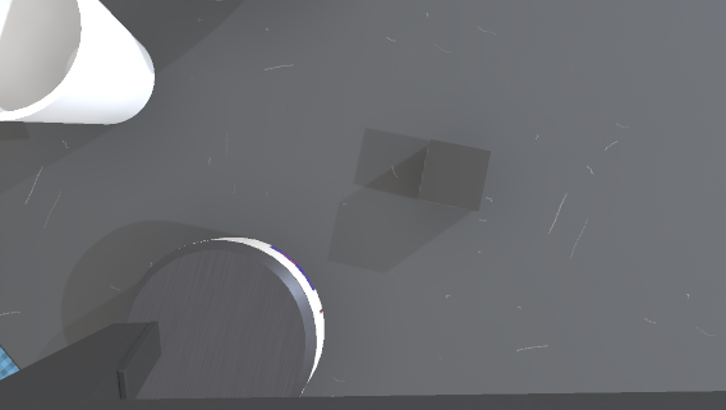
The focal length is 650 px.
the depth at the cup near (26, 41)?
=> 11.2 in
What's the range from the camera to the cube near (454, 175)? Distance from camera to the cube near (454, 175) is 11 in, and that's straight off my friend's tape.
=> 11 in
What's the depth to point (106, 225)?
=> 12.5 in
